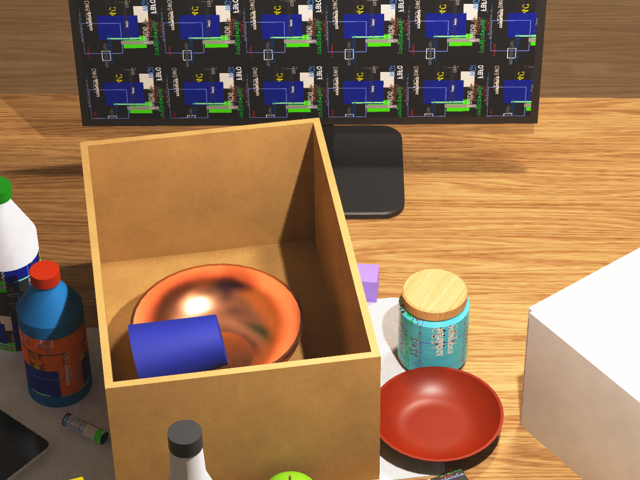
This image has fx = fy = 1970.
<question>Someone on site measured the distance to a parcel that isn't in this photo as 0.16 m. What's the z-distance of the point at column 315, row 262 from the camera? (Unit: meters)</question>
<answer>2.21 m.</answer>
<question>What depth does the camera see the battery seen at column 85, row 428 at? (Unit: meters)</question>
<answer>2 m.</answer>
